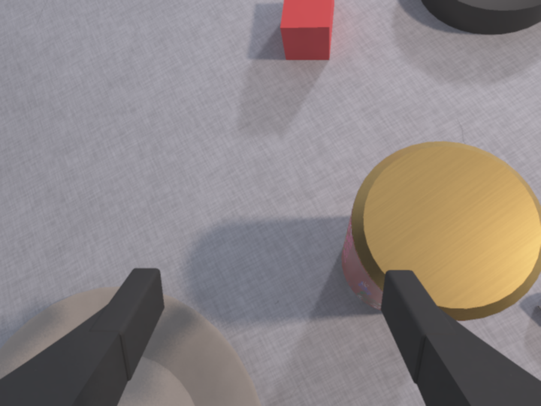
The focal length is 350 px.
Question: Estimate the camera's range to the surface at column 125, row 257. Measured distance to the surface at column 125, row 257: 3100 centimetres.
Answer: I think there's been a mix-up: it looks like 27.1 centimetres, not 3100 centimetres.

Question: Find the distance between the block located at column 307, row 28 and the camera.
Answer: 26 centimetres

